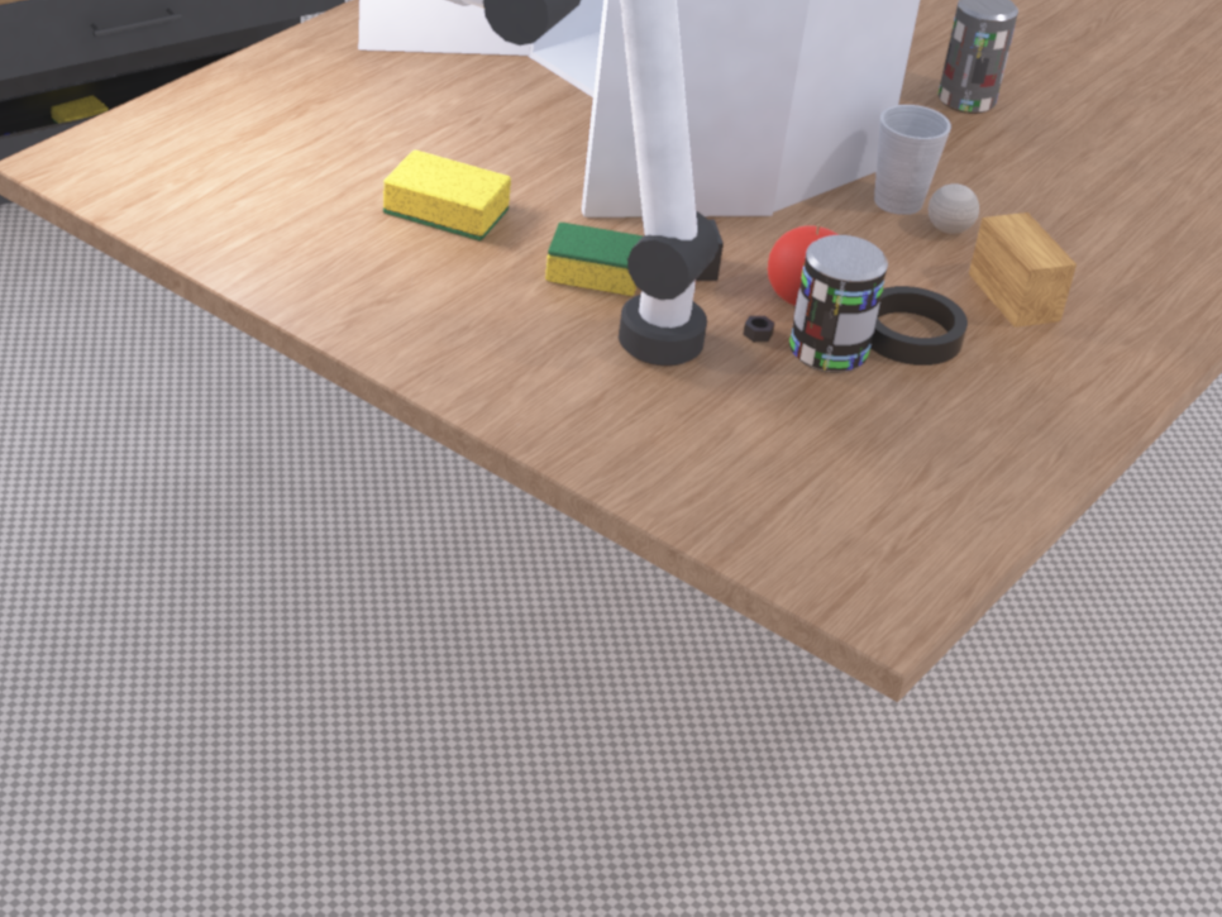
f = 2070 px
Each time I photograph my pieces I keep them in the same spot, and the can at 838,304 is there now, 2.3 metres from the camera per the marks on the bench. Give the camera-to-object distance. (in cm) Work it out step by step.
Distance from the camera = 230.0 cm (your figure)
So the depth is 230.0 cm.
